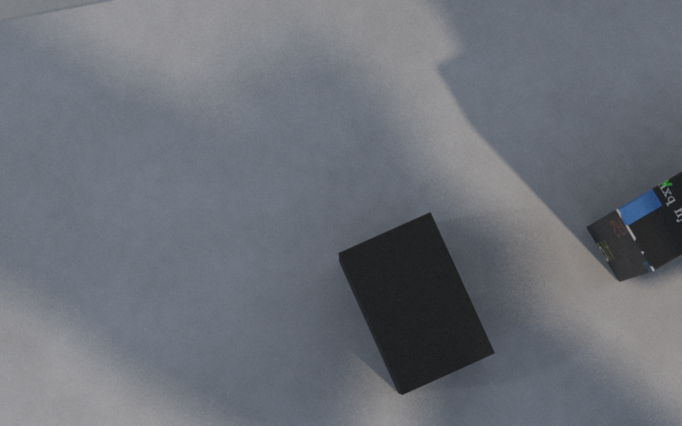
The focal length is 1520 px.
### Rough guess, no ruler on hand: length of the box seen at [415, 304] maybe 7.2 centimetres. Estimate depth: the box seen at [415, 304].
Roughly 61 centimetres

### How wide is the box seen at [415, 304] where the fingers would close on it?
Roughly 4.2 centimetres

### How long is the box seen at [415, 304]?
Roughly 6.2 centimetres

